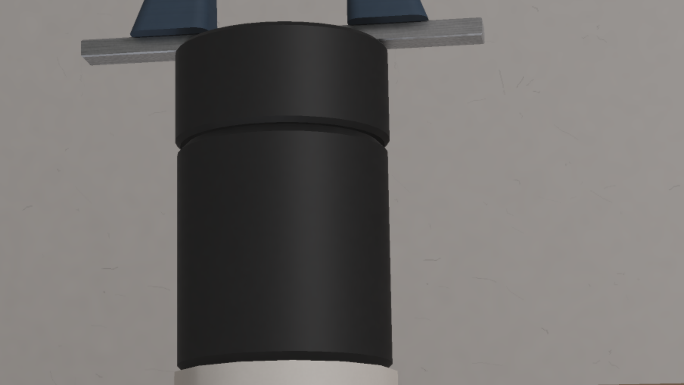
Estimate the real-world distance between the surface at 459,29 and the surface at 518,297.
33.2 inches
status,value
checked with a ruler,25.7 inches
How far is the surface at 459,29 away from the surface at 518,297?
25.7 inches
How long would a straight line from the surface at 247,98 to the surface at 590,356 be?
26.7 inches
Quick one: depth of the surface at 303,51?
19.3 inches
